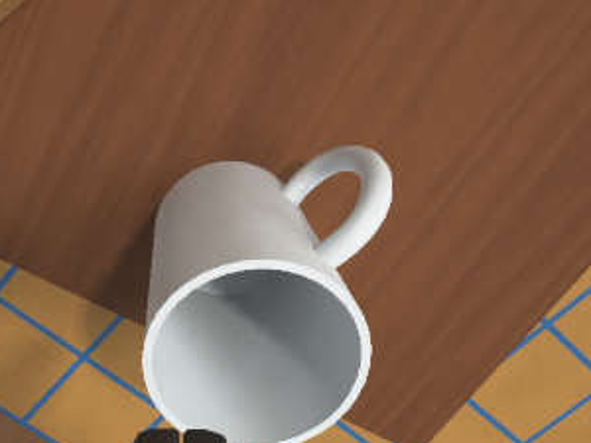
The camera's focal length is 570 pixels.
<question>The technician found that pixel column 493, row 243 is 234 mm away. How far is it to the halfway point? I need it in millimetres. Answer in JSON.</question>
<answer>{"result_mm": 117}</answer>
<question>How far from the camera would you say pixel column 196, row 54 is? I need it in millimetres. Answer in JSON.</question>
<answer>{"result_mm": 188}</answer>
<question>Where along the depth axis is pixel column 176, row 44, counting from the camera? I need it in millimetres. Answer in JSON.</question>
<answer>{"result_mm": 185}</answer>
